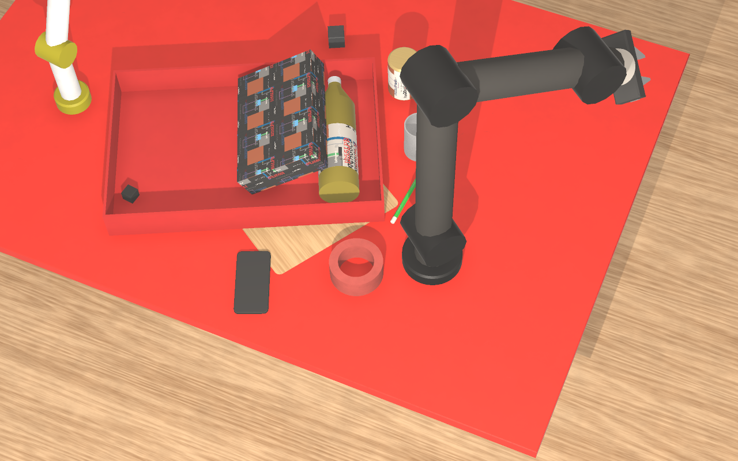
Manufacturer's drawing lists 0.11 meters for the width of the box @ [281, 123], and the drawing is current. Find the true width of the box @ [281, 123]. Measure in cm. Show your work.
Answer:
Actual size ≈ 11.0 cm (as stated)
There's nothing to calculate: the width is 11.0 cm.
